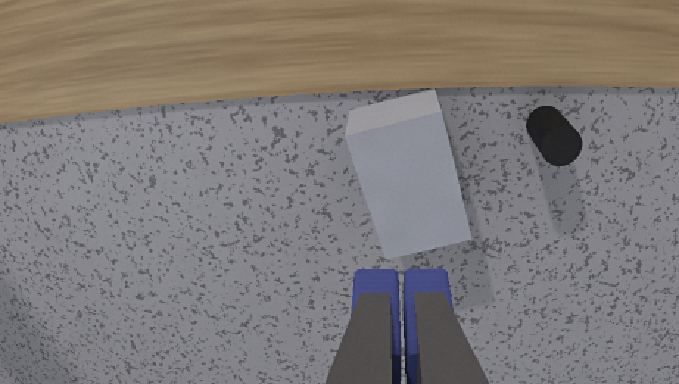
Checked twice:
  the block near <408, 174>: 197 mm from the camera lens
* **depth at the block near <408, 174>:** 197 mm
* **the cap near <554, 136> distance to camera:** 189 mm
